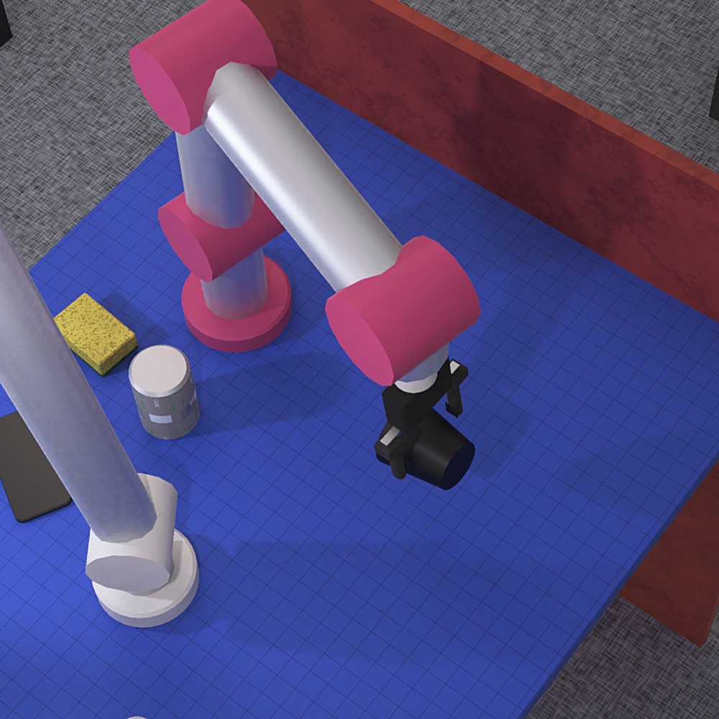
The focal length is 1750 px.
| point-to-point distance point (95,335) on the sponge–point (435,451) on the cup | 1.7 feet |
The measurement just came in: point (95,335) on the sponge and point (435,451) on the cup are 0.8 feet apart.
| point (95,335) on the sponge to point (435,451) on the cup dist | 0.8 feet |
